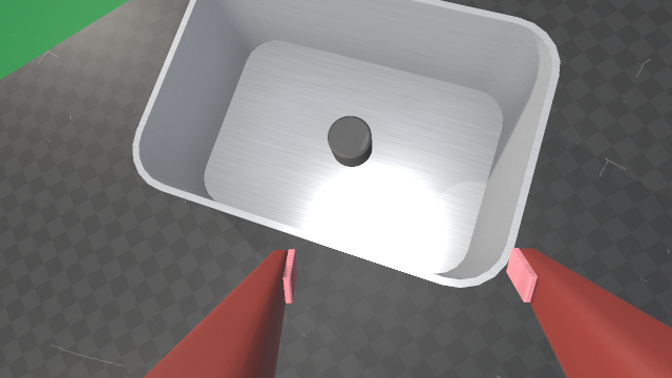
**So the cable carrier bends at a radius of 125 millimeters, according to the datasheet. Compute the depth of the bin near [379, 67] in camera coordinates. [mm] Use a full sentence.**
The bin near [379, 67] sits 257 millimeters from the camera.

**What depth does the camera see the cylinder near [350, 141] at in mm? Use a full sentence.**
The distance from the camera to the cylinder near [350, 141] is 225 millimeters.

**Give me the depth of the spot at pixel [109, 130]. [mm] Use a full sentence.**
The spot at pixel [109, 130] sits 274 millimeters from the camera.

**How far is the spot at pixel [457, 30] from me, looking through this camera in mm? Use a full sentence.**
The camera sees the spot at pixel [457, 30] at a depth of 197 millimeters.

